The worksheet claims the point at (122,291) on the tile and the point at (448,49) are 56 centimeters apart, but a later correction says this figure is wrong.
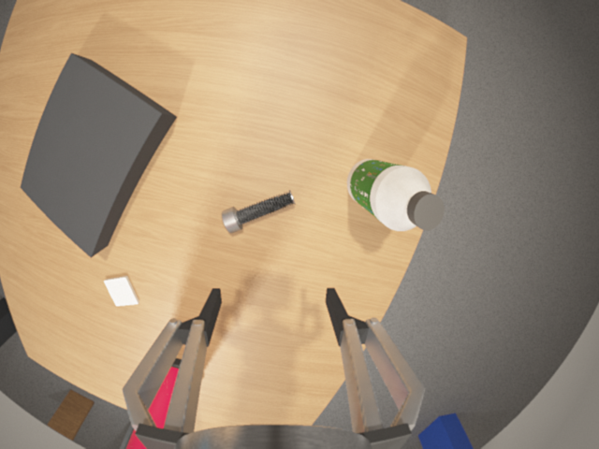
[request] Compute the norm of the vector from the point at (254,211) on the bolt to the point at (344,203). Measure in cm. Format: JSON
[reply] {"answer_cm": 12}
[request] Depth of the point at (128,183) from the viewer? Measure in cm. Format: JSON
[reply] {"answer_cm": 27}
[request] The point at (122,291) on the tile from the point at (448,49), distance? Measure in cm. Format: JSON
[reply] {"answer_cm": 63}
